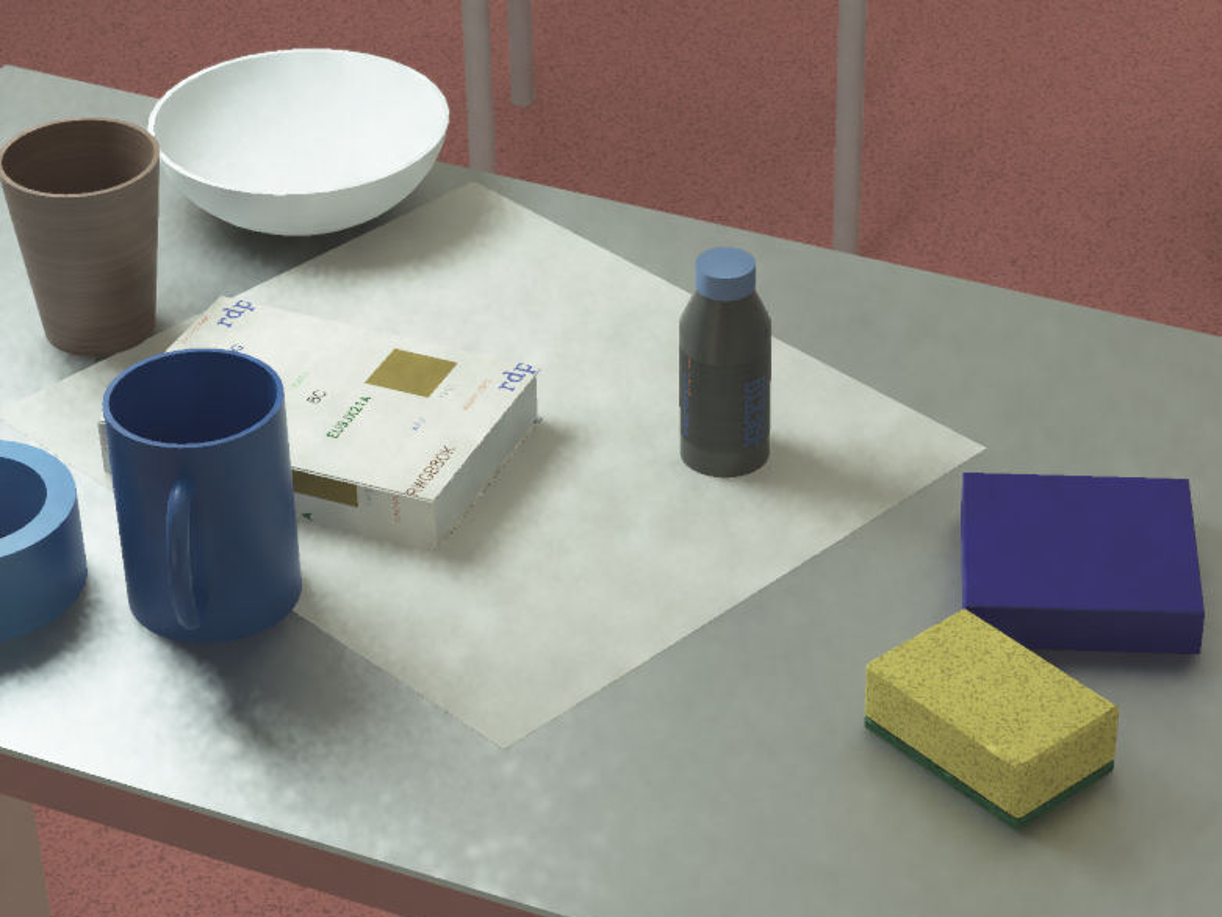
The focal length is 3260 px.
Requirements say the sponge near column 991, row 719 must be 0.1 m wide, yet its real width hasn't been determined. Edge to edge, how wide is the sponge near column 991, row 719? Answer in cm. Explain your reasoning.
Distance from the camera ≈ 147.5 cm
Edges: (946, 782), (1032, 653)
Apparent span = √((1032 − 946)² + (782 − 653)²) = 155 px
Real span = distance from the camera × apparent span ÷ focal length = 147.5 × 155 ÷ 3260 = 7.0 cm
